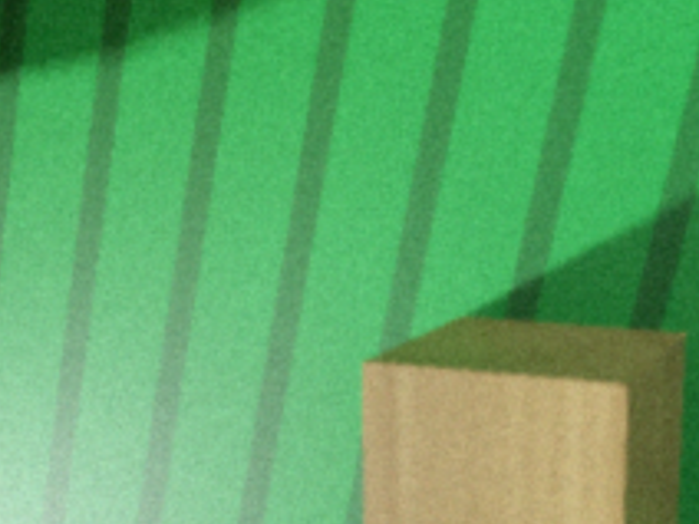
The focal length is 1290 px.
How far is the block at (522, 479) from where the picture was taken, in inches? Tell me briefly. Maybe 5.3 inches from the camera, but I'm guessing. Approximately 4.6 inches.
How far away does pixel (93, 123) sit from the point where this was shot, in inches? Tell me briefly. Pixel (93, 123) sits about 6.4 inches away.
